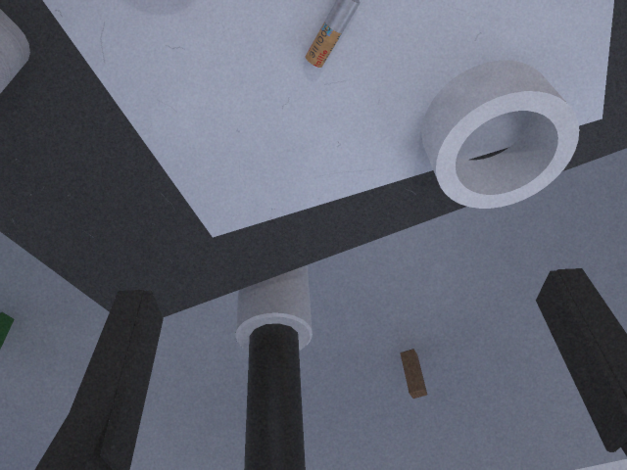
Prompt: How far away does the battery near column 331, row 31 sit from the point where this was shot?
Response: 31.9 cm

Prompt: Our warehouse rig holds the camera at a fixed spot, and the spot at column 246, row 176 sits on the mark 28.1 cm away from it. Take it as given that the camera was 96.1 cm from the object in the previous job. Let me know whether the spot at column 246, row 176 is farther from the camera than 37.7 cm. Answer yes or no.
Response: No

